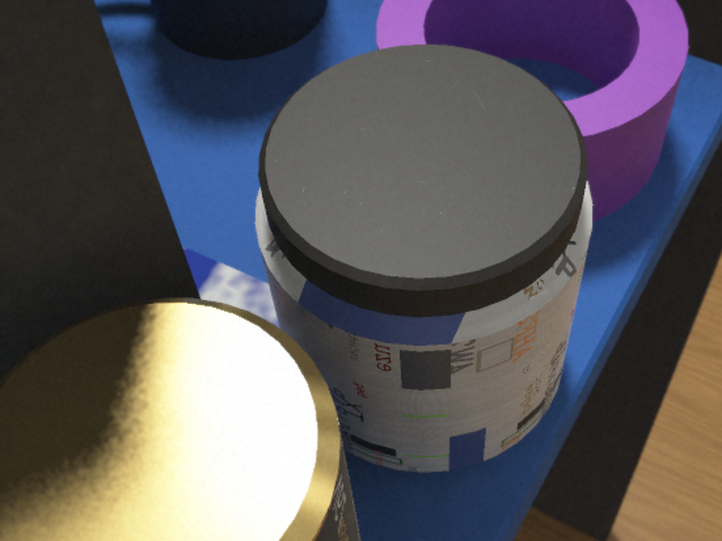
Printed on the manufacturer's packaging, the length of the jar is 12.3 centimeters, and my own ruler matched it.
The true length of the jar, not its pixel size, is 12.3 centimeters.
